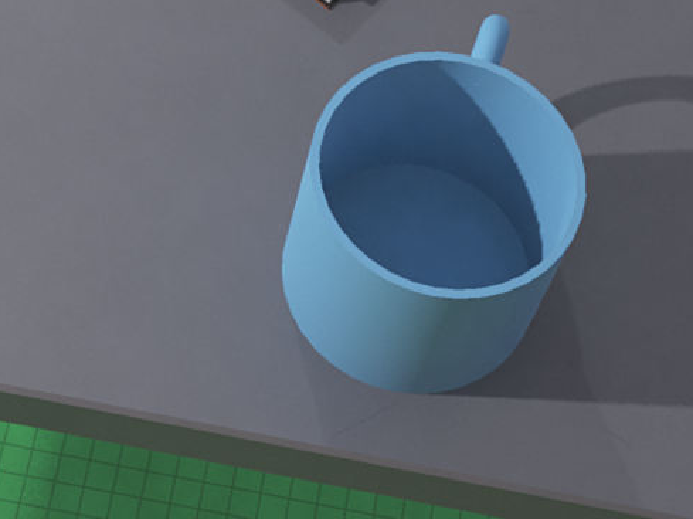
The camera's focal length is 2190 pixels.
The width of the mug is 115 mm.
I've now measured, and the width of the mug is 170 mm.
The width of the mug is 170 mm.
